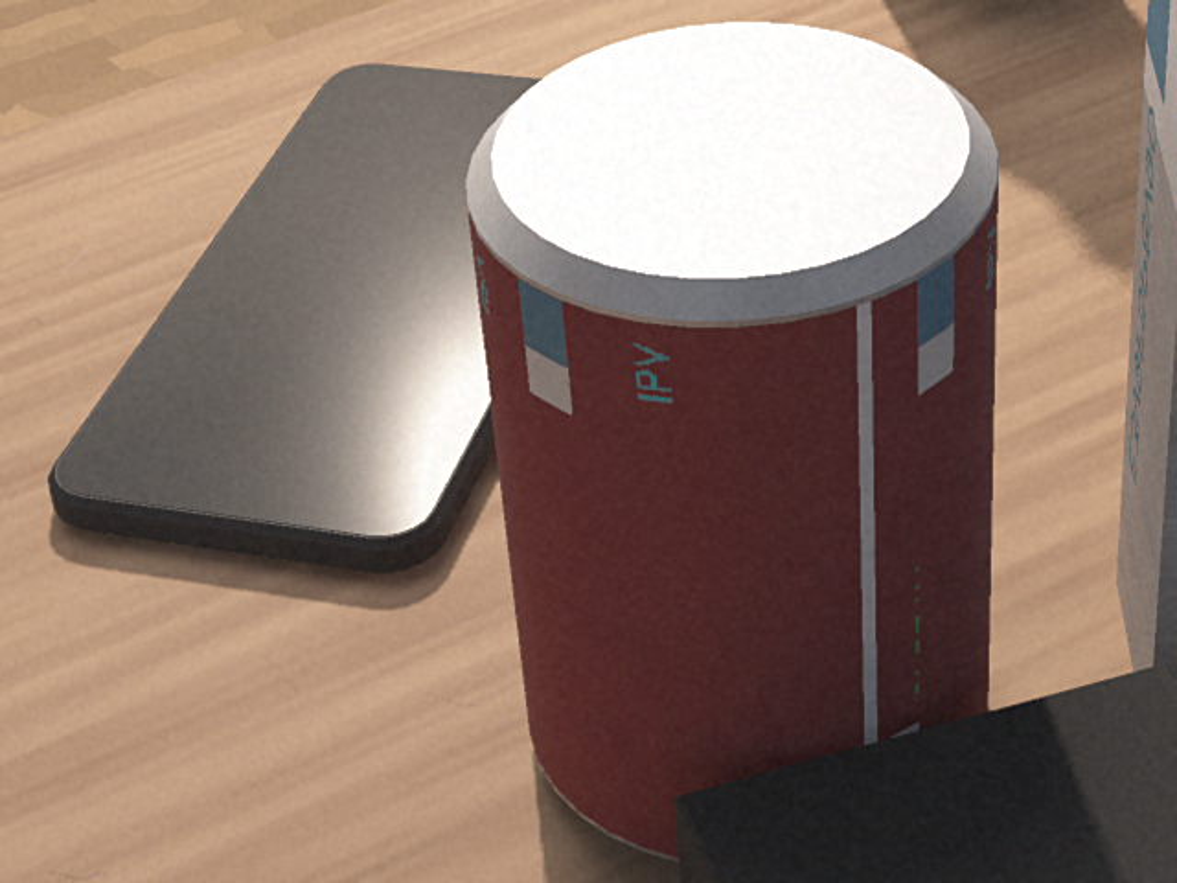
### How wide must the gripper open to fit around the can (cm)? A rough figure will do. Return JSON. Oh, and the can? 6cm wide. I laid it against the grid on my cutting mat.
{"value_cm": 6}

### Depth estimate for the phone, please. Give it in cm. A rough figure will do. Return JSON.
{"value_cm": 45}

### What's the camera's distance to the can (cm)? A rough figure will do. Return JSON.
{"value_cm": 31}

